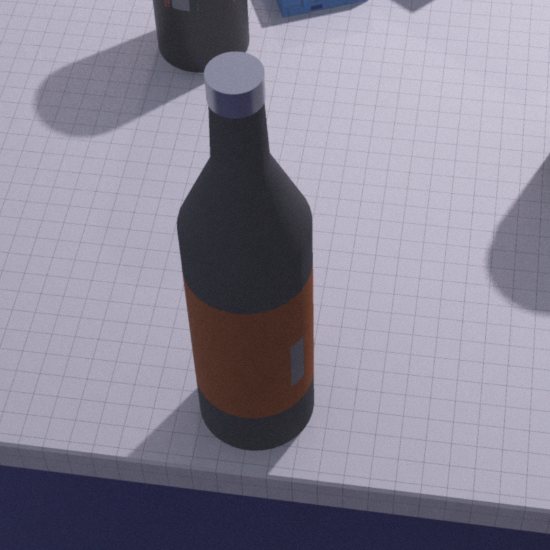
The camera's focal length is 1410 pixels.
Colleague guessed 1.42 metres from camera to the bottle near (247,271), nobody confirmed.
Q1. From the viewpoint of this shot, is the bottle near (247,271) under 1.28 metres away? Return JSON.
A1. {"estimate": true}

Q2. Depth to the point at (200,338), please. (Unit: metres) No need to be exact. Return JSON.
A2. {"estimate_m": 0.83}

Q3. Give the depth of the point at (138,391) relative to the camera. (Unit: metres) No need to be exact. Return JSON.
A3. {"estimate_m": 0.94}

